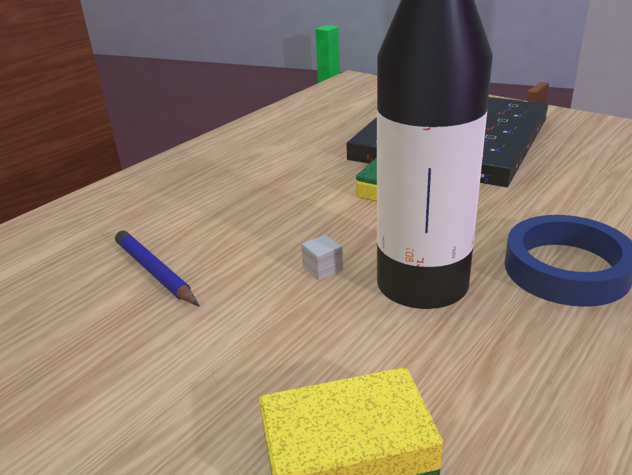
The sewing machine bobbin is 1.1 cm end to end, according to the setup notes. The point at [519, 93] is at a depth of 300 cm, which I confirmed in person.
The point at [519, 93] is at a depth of 300 cm.
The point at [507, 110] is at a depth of 71.5 cm.
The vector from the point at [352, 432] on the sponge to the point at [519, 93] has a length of 298.4 cm.
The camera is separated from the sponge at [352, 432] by 31.4 cm.
